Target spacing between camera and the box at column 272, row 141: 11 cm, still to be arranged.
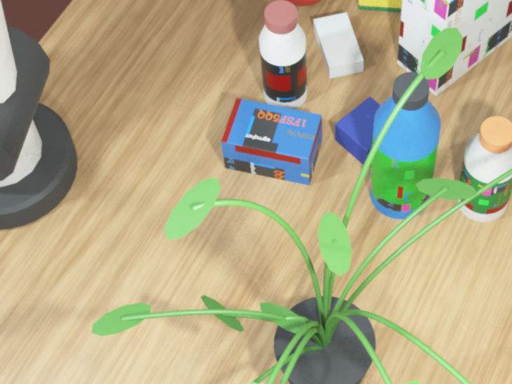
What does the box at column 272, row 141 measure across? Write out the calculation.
Distance from the camera ≈ 101.5 cm
Edges: (224, 131), (318, 150)
Span in the image = √((318 - 224)² + (150 - 131)²) = 96 px
Focal length ≈ 1090 px
True span = distance from the camera · span in the image / focal length = 101.5 · 96 / 1090 = 8.9 cm
